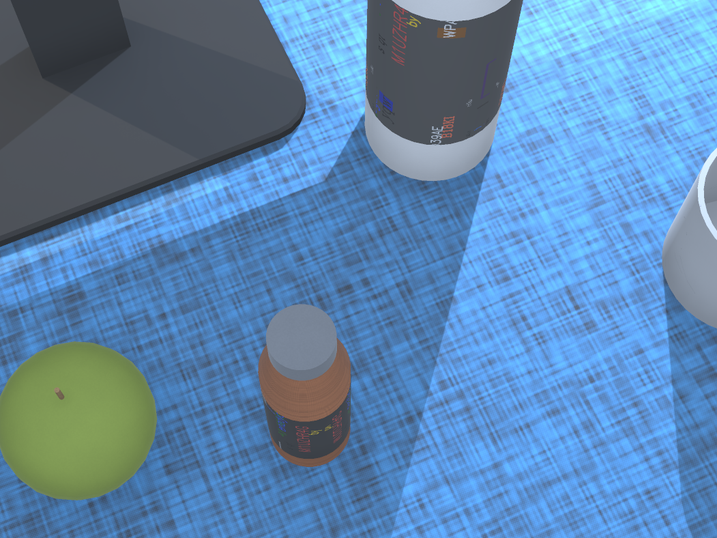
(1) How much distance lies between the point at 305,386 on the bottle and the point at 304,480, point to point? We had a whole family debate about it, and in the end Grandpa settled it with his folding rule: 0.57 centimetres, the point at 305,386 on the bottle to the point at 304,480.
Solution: I think there's been a mix-up: it looks like 10.8 centimetres, not 0.57 centimetres.
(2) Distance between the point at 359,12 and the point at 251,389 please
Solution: About 24.9 centimetres.
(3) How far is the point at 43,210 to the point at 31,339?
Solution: About 7.3 centimetres.
